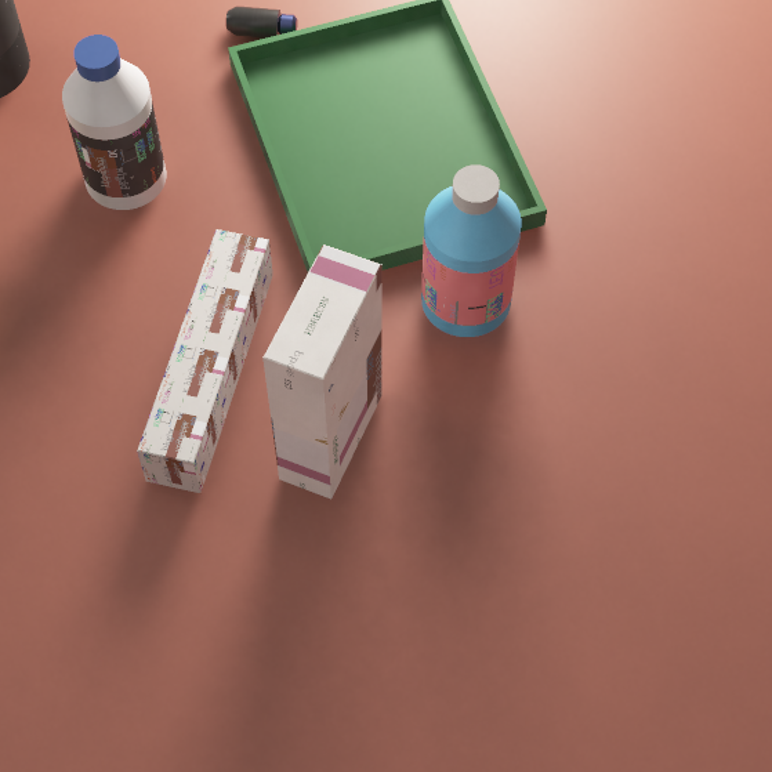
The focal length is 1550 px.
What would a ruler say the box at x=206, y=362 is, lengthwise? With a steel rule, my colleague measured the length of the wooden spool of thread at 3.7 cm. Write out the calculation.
Depth: about 105.5 cm
Opposite edges: (164, 485), (247, 236)
Size in pixels = sqrt((247 - 164)^2 + (485 - 236)^2) = 262 px
Actual size = depth * size in pixels / focal length = 105.5 * 262 / 1550 = 17.8 cm
